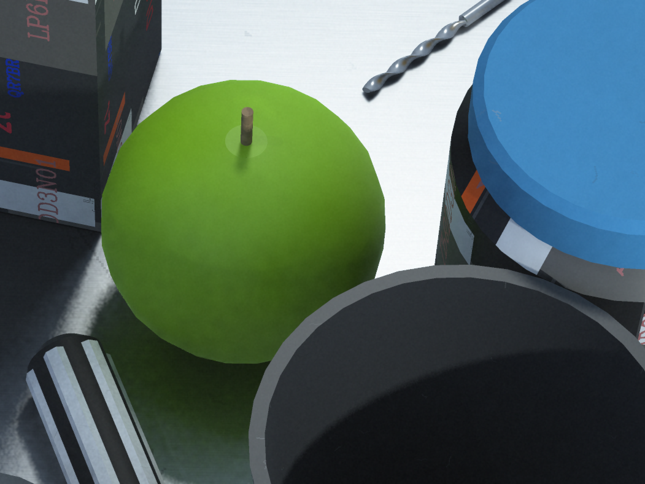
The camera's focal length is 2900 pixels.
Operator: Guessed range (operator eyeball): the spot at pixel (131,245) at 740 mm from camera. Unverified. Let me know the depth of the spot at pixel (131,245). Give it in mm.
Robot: 623
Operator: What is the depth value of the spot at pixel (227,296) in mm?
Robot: 616
